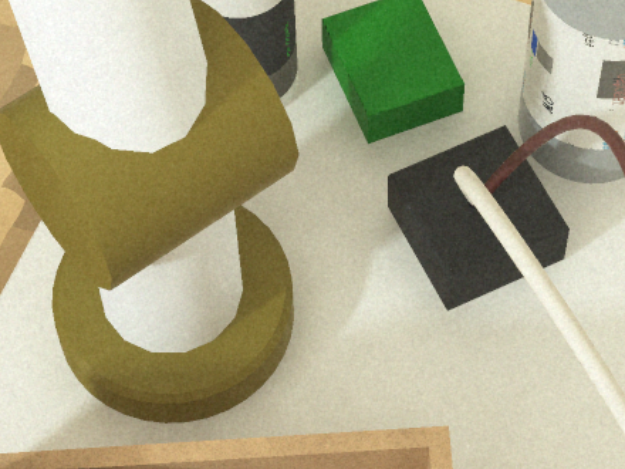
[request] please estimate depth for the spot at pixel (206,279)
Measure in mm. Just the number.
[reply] 1109
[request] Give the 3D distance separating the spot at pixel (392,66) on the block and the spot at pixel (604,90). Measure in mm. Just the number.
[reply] 152
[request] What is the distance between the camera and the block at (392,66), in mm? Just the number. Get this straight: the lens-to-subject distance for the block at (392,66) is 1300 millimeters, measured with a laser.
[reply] 1300
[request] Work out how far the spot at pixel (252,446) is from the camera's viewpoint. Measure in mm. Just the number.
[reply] 1082
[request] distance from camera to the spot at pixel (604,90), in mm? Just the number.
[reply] 1200
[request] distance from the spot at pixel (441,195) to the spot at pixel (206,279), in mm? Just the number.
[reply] 175
